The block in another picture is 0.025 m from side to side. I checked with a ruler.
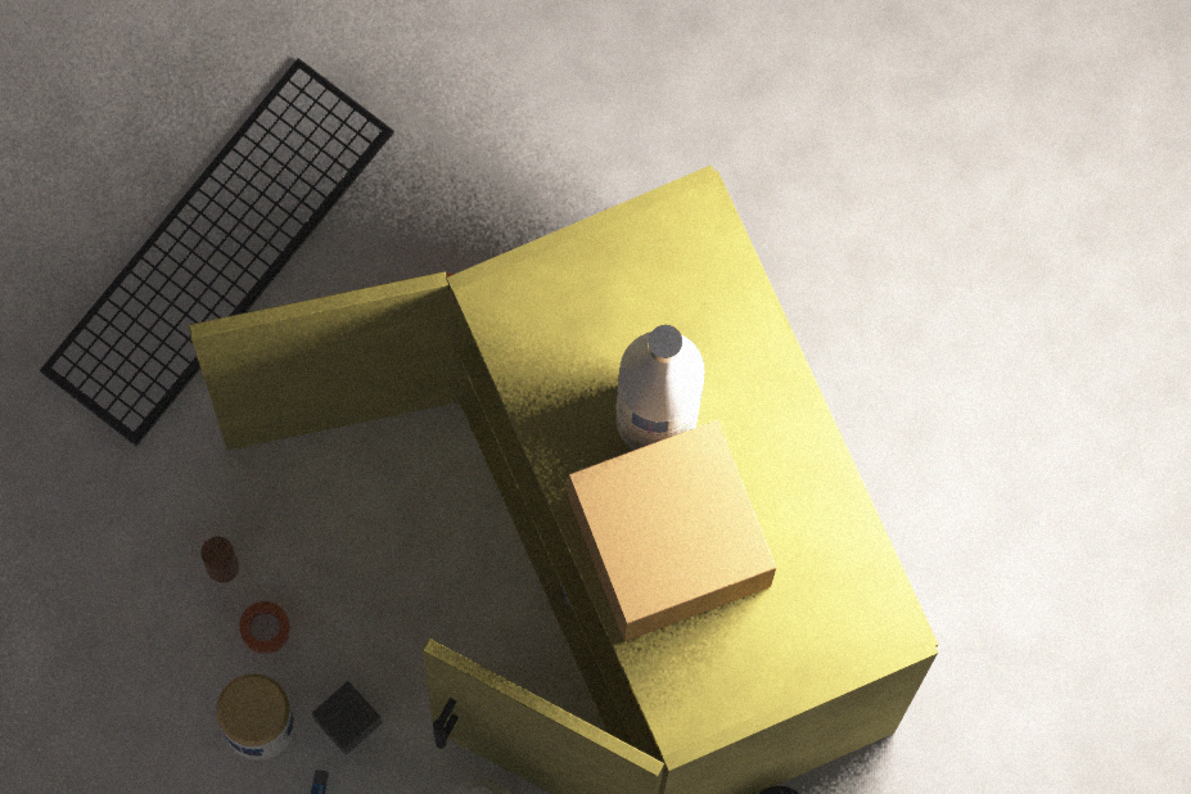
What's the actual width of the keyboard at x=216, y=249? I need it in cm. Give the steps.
Depth: about 465.7 cm
Edges: (170, 212), (264, 290)
Size in pixels = sqrt((264 - 170)^2 + (290 - 212)^2) = 122 px
Focal length: about 4420 px
Actual size = depth * size in pixels / focal length = 465.7 * 122 / 4420 = 12.9 cm
